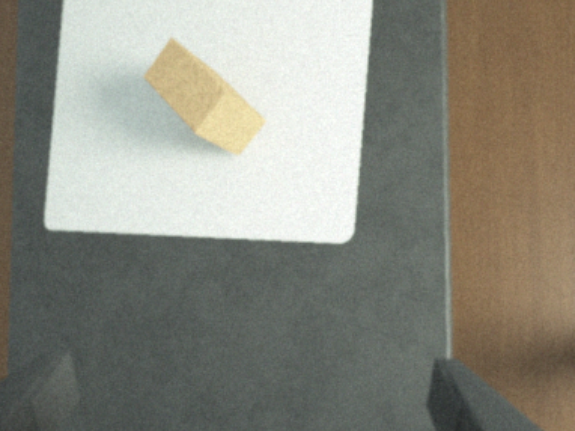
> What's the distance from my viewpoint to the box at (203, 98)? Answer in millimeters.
400
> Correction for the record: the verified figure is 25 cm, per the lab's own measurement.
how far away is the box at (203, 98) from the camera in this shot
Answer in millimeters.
250
